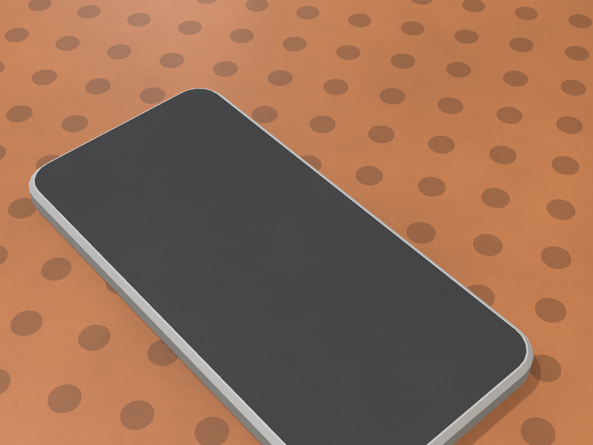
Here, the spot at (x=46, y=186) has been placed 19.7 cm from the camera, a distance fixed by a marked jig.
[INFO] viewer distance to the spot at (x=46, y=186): 19.7 cm
